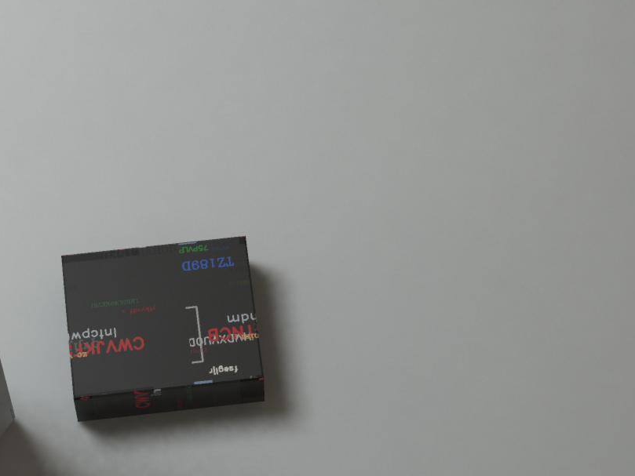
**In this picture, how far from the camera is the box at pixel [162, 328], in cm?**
93

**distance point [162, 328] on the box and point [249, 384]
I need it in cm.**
4.3

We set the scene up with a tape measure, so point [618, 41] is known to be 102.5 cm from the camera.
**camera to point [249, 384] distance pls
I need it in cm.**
92.4

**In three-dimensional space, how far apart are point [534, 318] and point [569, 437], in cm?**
5.5

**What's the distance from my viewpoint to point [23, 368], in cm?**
94.7

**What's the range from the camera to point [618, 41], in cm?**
102.5

